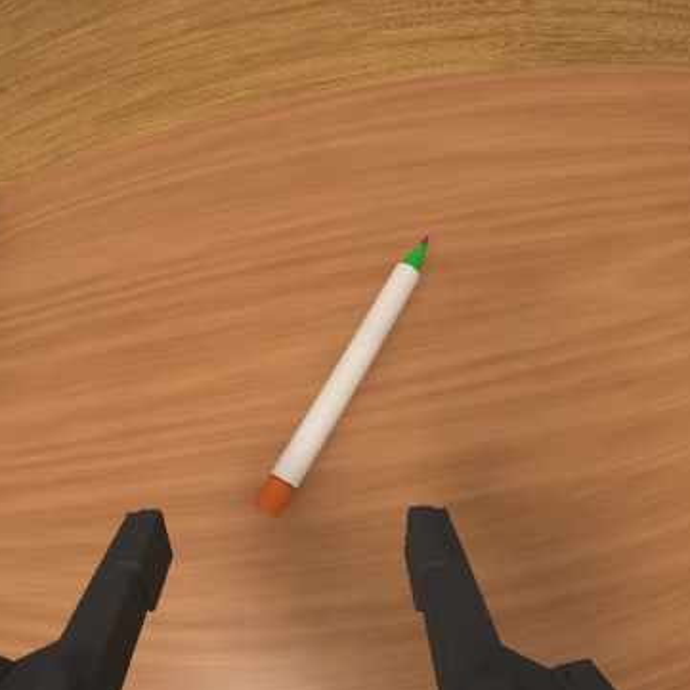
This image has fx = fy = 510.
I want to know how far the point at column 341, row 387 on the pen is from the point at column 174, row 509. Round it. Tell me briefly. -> About 8 centimeters.
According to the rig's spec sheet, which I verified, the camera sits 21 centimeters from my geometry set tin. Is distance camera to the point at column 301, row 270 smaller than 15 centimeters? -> no
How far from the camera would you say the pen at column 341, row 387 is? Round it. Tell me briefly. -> About 19 centimeters.
